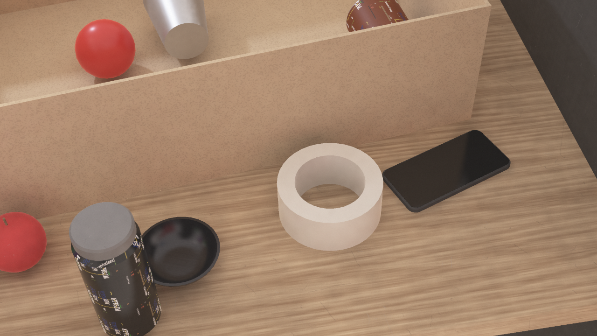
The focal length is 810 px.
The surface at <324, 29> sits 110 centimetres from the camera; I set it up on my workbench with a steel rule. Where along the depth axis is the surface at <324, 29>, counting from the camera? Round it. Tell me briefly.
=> 110 centimetres, going by the figure you gave.
